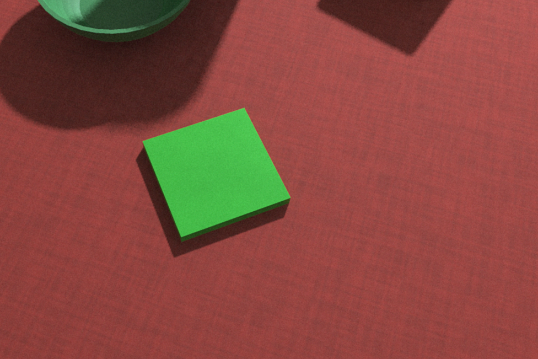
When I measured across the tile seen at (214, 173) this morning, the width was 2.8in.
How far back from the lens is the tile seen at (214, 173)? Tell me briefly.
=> 15.9in.
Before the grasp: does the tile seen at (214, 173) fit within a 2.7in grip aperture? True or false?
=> False
